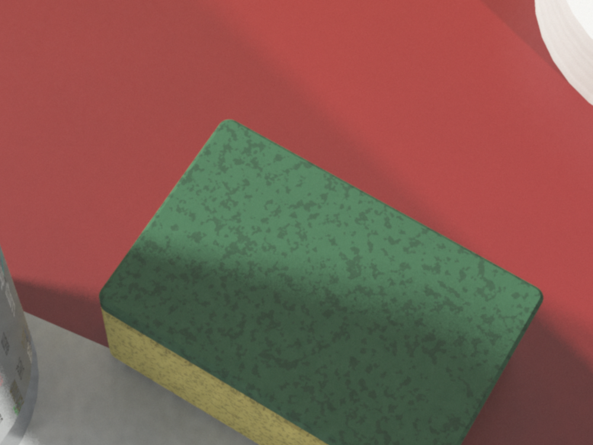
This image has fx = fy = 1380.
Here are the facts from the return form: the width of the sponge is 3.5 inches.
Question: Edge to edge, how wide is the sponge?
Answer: 3.5 inches

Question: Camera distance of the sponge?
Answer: 12.6 inches

